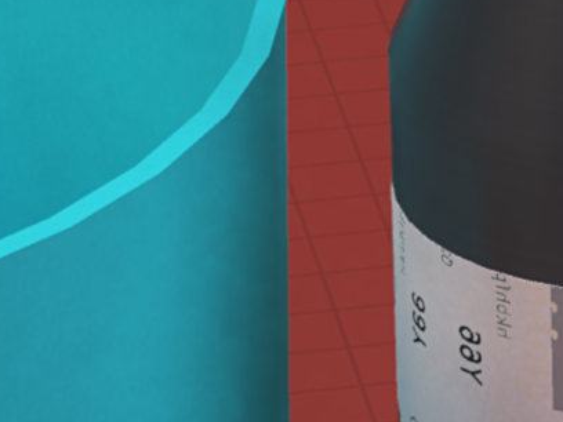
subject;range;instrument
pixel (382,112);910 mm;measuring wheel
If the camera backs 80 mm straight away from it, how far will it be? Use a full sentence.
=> Going by the figure you gave, it's 990 mm.
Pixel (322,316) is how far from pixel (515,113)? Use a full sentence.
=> The straight-line distance between pixel (515,113) and pixel (322,316) is 199 mm.
